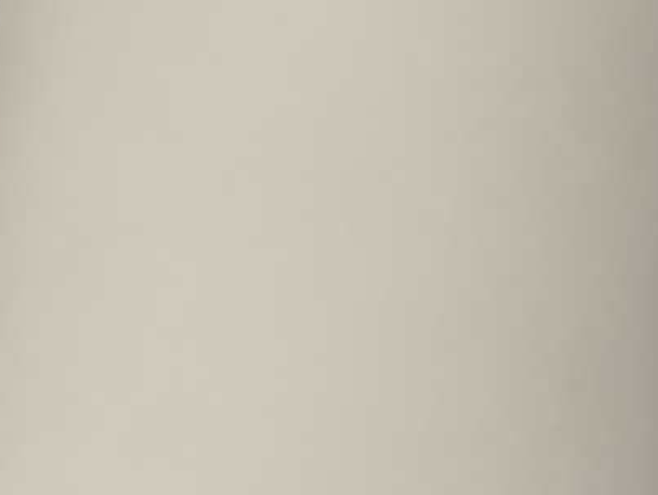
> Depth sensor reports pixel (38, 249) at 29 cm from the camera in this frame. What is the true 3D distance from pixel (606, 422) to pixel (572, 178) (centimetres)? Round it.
2 cm
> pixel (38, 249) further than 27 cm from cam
yep
